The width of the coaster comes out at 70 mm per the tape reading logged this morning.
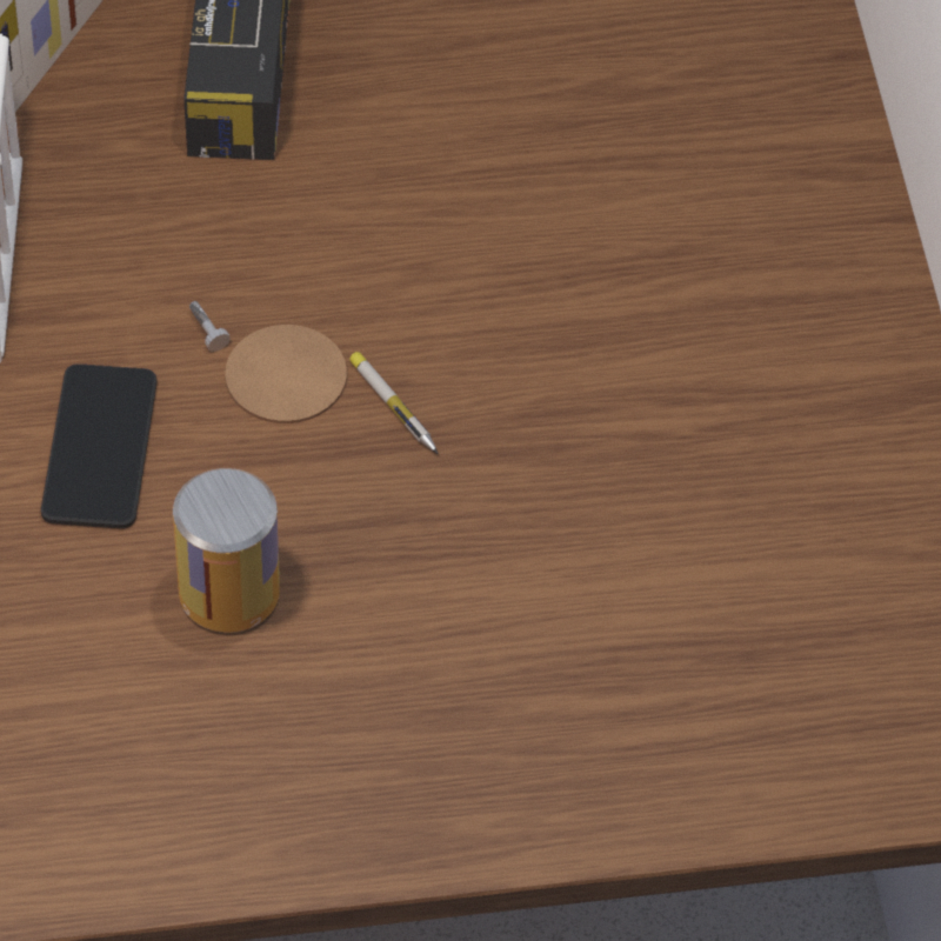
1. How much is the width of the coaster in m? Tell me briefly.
0.07 m wide.
